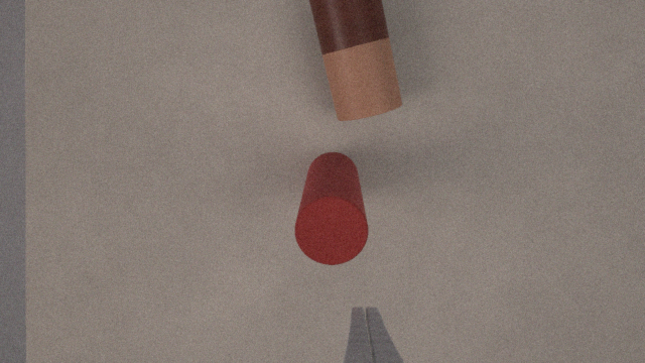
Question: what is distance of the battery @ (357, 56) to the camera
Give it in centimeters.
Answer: About 20 centimetres.

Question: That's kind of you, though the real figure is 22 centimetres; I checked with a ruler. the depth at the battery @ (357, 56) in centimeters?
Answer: Based on your figure, 22 centimetres.

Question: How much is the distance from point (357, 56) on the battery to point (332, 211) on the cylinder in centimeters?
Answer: I get 8 centimetres.

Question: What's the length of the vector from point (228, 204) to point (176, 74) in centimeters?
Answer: I get 8 centimetres.

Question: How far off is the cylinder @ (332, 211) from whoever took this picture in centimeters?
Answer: 19 centimetres from the camera.

